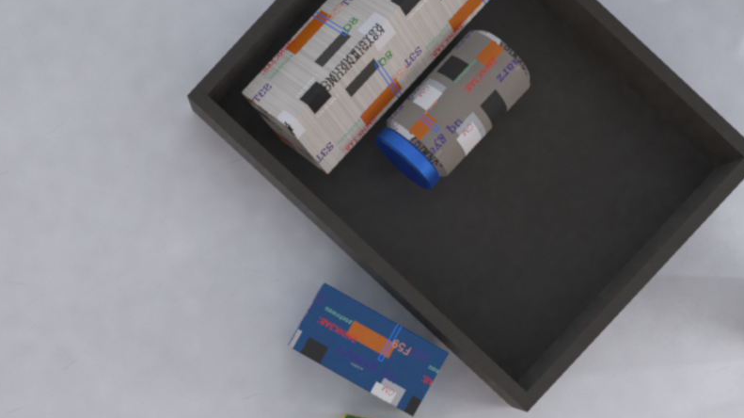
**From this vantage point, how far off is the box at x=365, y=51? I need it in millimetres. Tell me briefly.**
Close to 1080 millimetres.

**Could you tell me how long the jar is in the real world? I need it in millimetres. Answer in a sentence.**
I'd put the jar at 140 millimetres.

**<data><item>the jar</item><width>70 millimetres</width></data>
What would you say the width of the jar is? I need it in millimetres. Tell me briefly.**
70 millimetres

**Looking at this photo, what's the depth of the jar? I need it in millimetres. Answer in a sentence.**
It's 1100 millimetres away.

